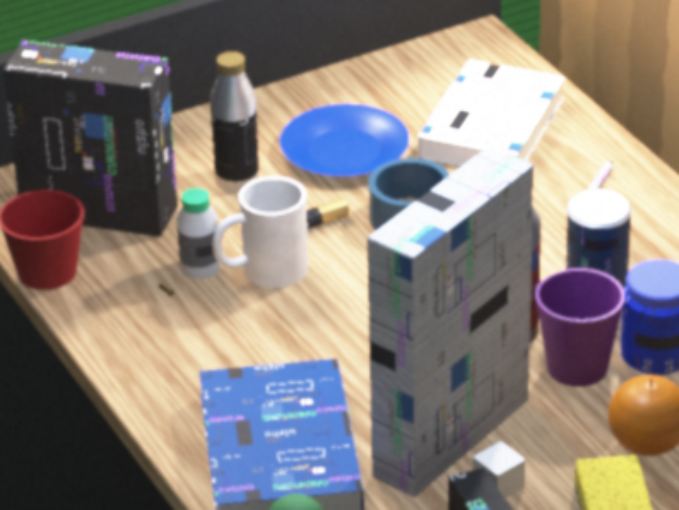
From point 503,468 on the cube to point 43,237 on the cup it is 0.6 m.
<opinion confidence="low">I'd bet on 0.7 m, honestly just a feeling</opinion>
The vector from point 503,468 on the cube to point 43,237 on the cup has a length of 0.6 m.
